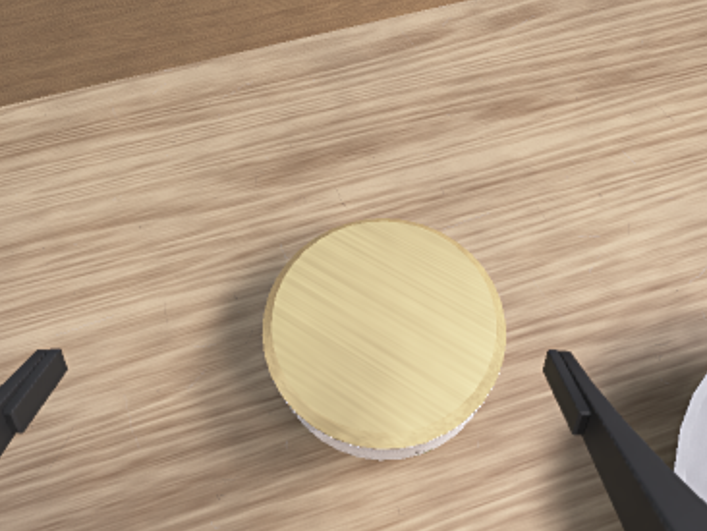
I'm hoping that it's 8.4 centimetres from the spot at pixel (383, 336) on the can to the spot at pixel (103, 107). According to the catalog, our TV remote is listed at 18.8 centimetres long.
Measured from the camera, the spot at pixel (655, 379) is 19.4 centimetres away.
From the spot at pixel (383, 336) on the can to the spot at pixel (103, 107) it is 21.6 centimetres.
